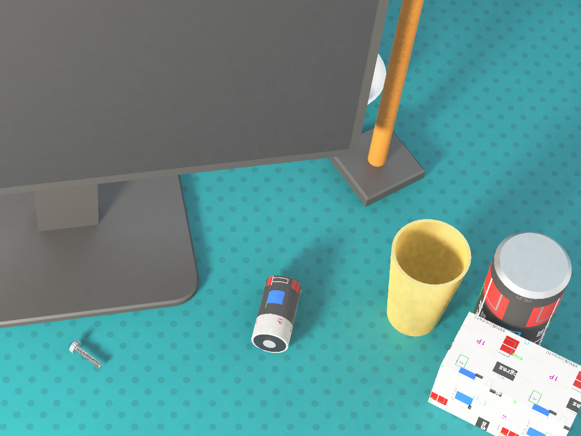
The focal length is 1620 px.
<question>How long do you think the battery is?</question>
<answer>Around 0.07 metres long.</answer>
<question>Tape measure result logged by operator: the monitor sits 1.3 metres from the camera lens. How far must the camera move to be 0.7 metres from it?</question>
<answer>That would be 0.6 metres.</answer>
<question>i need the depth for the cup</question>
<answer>That's 1.42 metres.</answer>
